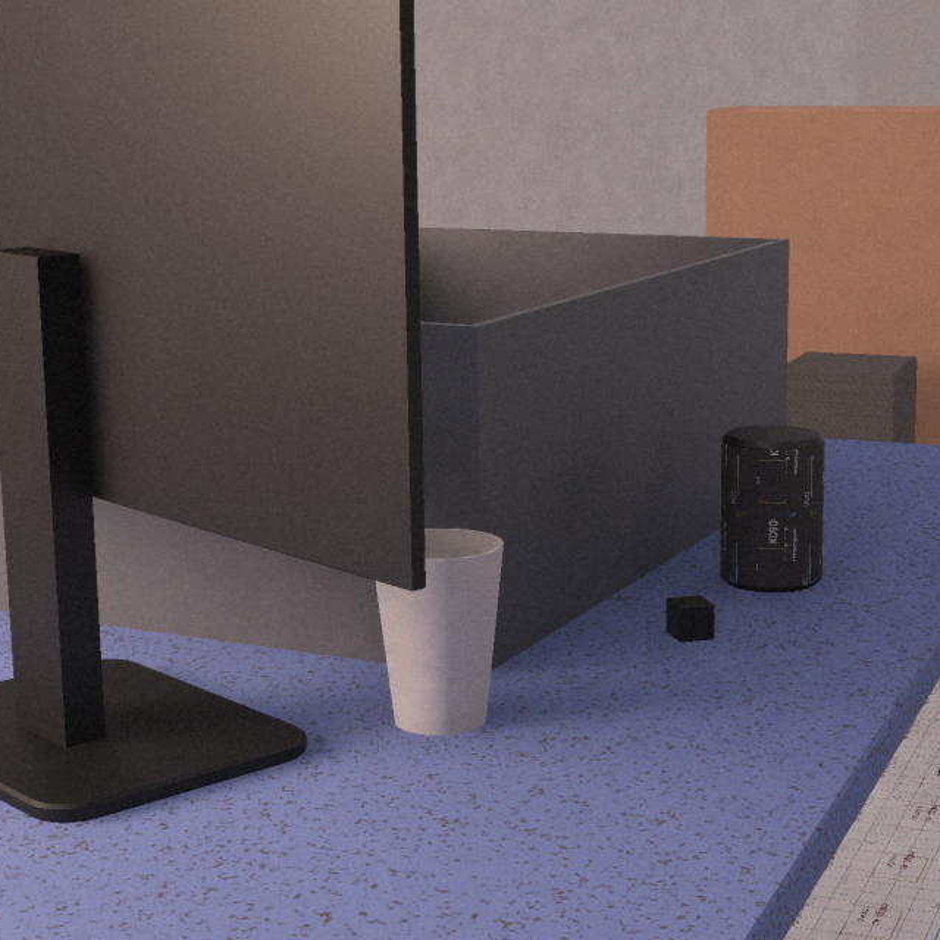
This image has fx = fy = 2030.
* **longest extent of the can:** 121 millimeters
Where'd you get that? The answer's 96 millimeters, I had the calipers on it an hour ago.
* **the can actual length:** 96 millimeters
